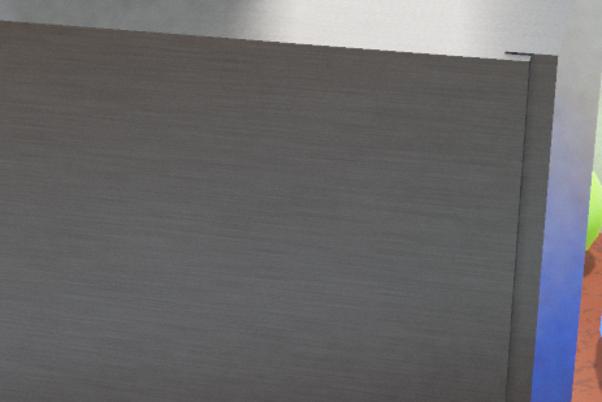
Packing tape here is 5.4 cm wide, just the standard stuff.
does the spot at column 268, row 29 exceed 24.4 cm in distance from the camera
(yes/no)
yes
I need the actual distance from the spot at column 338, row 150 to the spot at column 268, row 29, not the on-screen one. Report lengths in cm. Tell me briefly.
About 3 cm.
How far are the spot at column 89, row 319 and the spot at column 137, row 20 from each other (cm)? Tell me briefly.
The distance is about 7.2 cm.
